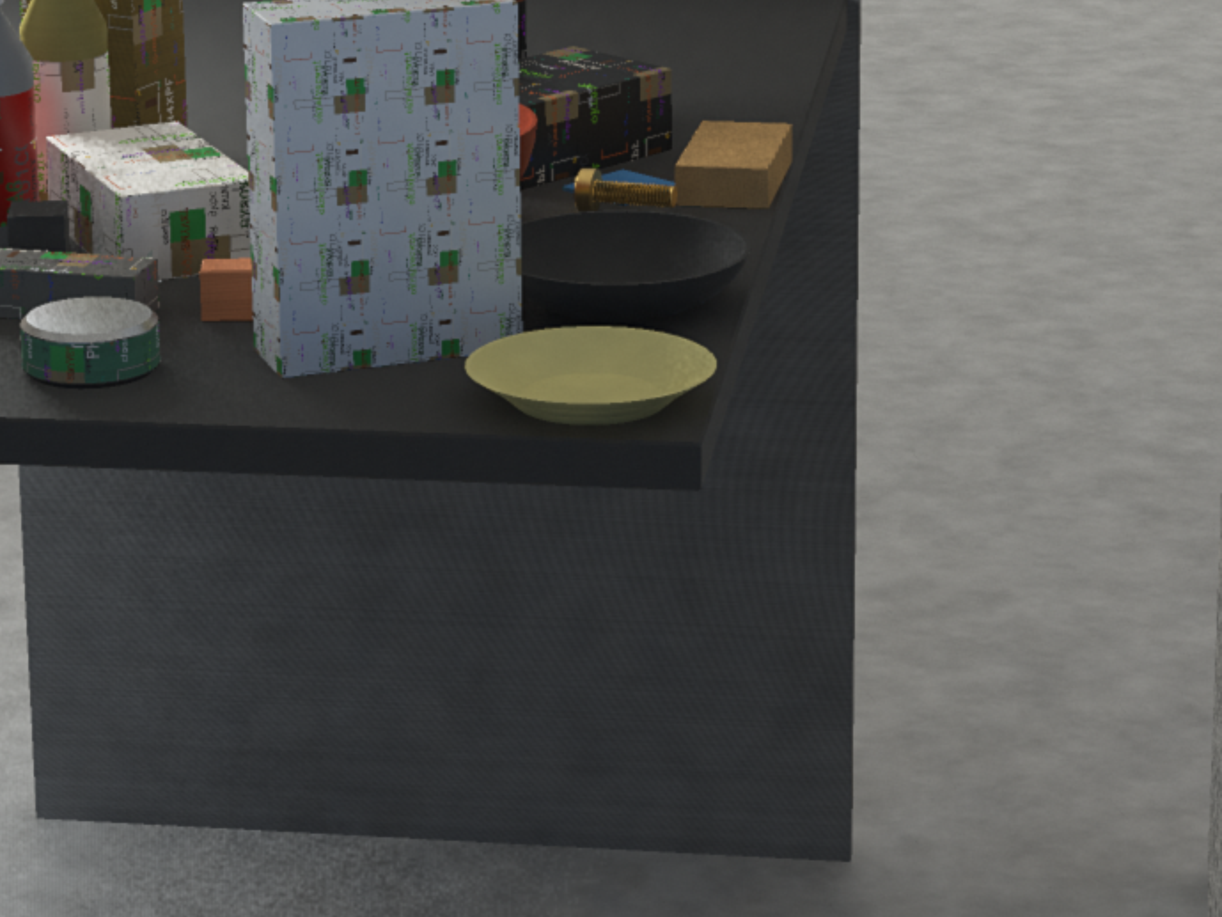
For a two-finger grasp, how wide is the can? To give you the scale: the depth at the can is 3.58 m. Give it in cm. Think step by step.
Distance: about 358.0 cm, as given
Edges: (22, 342), (158, 342)
Size in the image = 158 - 22 = 136 px
Focal length: about 4260 px
Actual size = distance * size in the image / focal length = 358.0 * 136 / 4260 = 11.4 cm
